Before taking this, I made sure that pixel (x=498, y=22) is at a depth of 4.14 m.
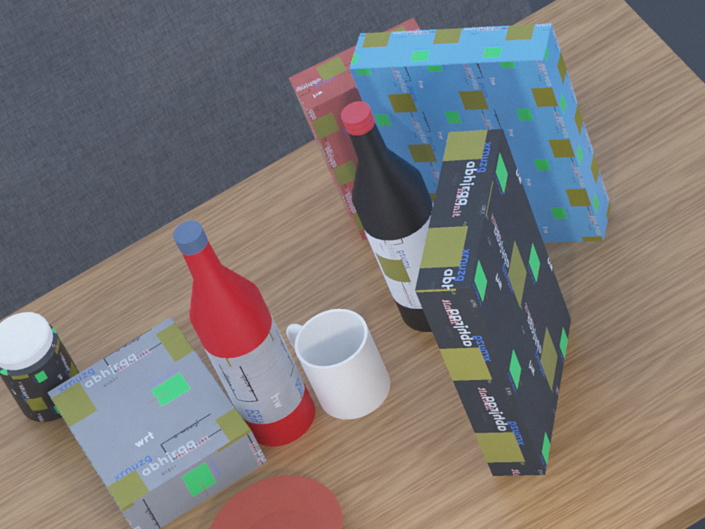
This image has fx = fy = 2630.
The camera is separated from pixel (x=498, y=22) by 4.14 m.
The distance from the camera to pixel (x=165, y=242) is 3.52 m.
